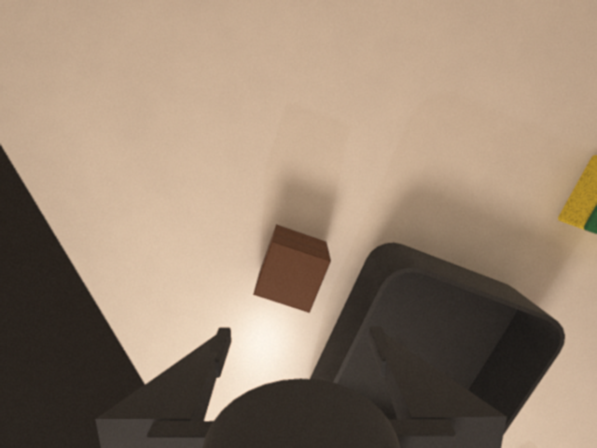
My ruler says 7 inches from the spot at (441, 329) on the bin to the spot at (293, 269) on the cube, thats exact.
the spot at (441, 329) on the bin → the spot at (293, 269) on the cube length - 7 inches
